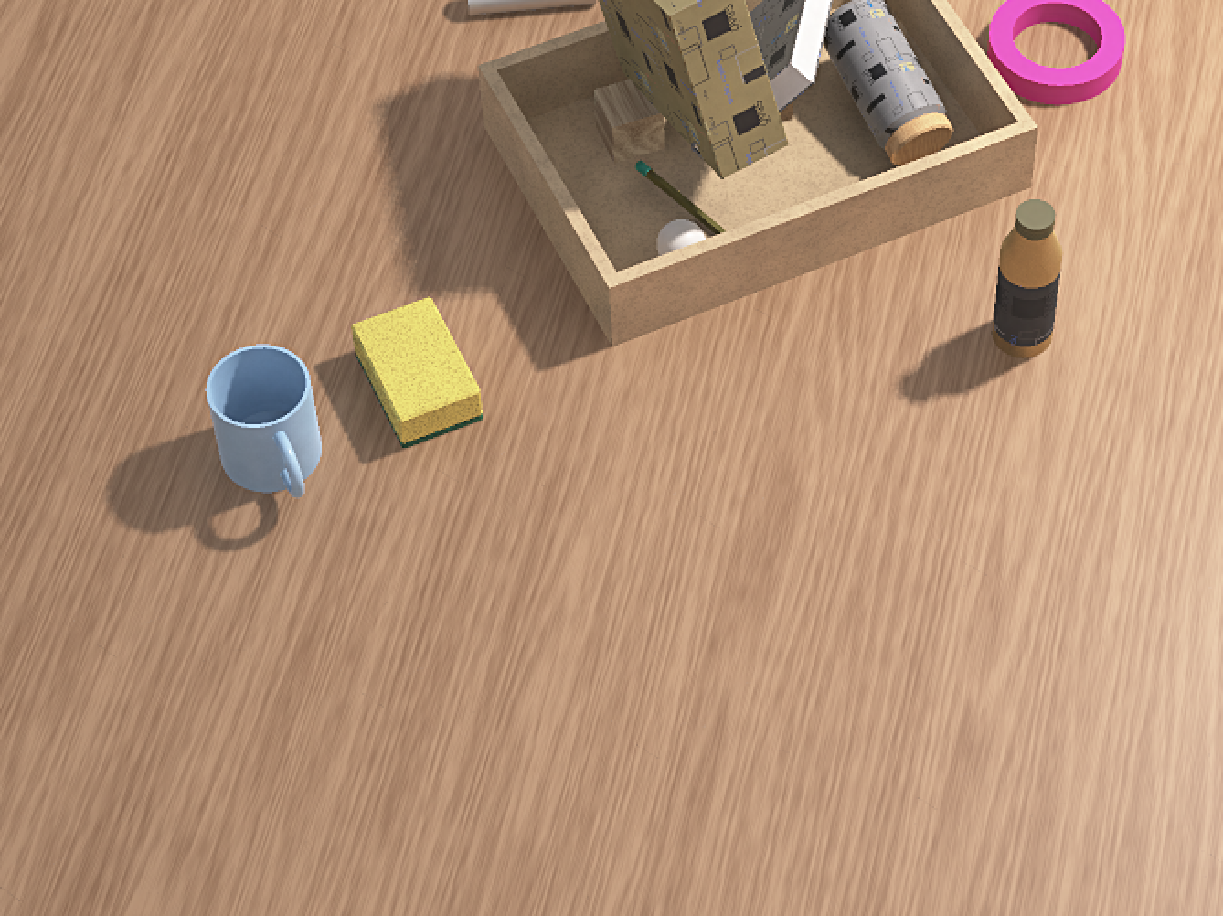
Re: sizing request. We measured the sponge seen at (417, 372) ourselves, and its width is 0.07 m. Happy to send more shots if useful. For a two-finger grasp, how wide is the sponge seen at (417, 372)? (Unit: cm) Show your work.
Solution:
Real span = 7.0 cm (your figure)
So the width is 7.0 cm.
